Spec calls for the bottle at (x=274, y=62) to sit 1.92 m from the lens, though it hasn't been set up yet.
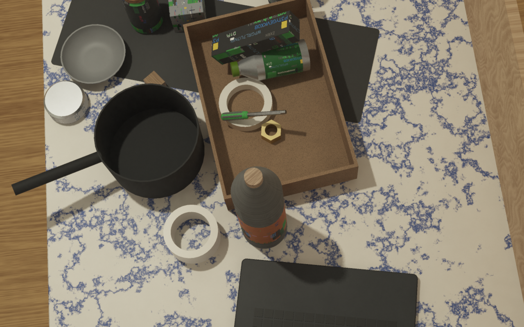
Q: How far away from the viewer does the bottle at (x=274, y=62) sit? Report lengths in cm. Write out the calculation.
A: Physical size ≈ 5.4 cm
Edge pixels: (267, 51), (273, 77)
Size in pixels = √((273 - 267)² + (77 - 51)²) = 27 px
Focal length ≈ 900 px
Distance = focal length · physical size / size in pixels = 900 · 5.4 / 27 = 180.0 cm
